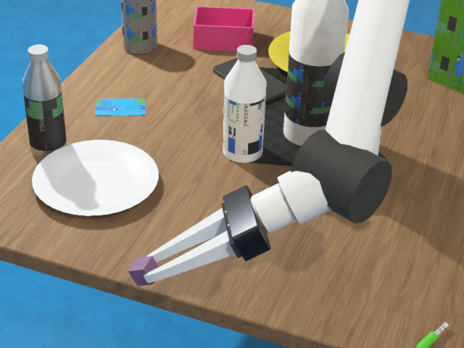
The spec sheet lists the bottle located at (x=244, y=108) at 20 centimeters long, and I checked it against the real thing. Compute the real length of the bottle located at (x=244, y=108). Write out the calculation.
Real span = 20.0 cm (as stated)
So the length is 20.0 cm.
